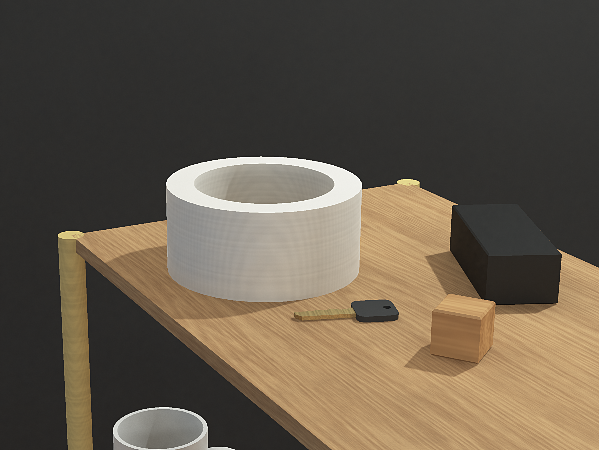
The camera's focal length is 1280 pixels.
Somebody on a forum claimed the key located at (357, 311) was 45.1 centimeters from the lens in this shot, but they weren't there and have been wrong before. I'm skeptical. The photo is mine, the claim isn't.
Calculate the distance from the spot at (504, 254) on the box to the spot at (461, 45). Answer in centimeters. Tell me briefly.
Straight line: 59 centimeters.
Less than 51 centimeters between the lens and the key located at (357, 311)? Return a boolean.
False
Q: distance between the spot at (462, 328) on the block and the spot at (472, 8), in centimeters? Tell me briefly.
Roughly 66.5 centimeters.
